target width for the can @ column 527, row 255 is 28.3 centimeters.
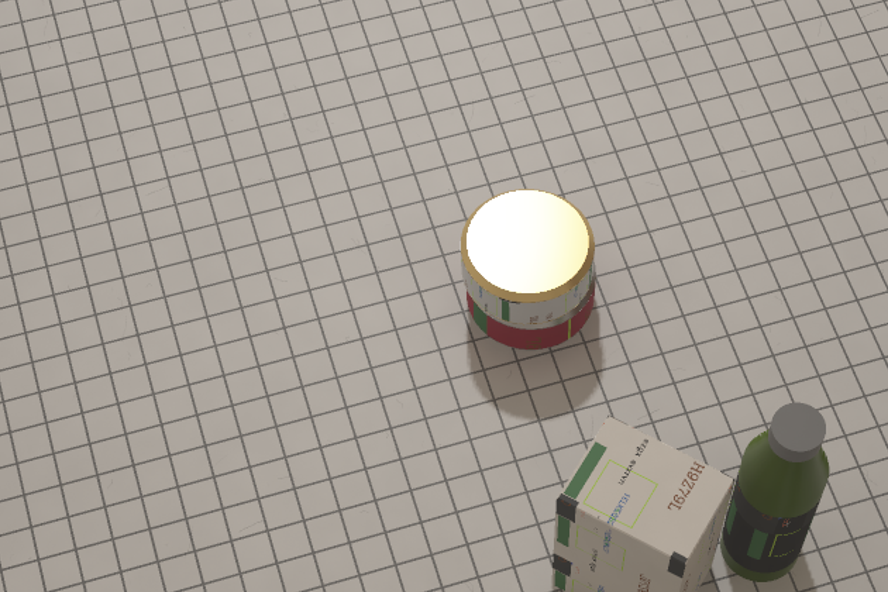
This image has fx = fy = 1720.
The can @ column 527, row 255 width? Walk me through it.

Distance: about 107.8 cm
Edge pixels: (461, 256), (594, 256)
Span in the image = 594 - 461 = 133 px
Actual span = distance * span in the image / focal length = 107.8 * 133 / 1720 = 8.3 cm
